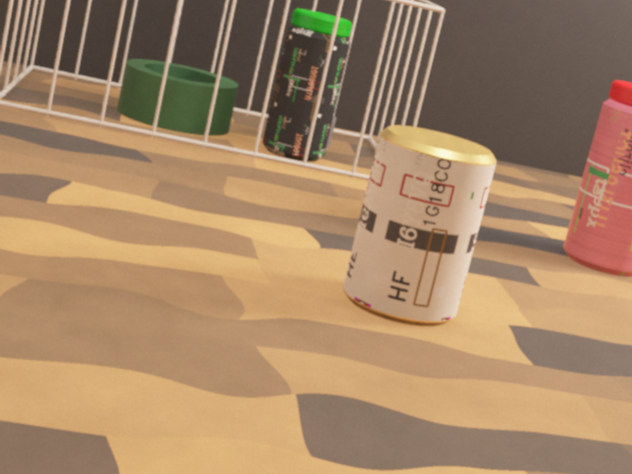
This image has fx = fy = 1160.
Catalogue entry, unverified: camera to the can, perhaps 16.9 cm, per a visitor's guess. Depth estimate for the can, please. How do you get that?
True size: about 7.3 cm
Edges: (361, 212), (475, 242)
Size in pixels = sqrt((475 - 361)^2 + (242 - 212)^2) = 118 px
Depth = focal length * true size / size in pixels = 1160 * 7.3 / 118 = 71.8 cm
